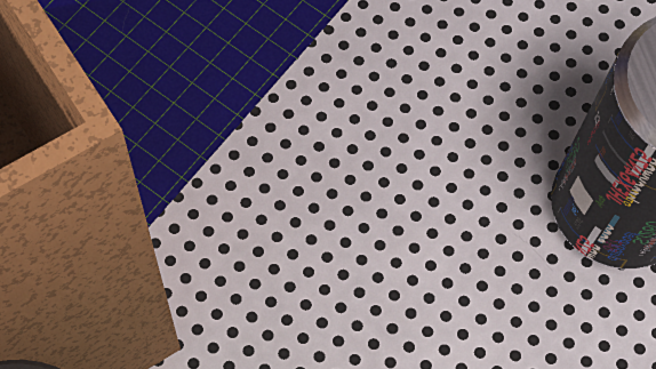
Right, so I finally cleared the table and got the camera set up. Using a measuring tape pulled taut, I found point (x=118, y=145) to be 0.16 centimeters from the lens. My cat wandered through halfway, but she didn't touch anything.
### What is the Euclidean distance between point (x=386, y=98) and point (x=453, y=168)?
4.8 centimeters.

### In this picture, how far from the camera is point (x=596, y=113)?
50 centimeters.

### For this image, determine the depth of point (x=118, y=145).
I think there's been a mix-up: it looks like 35.2 centimeters, not 0.16 centimeters.

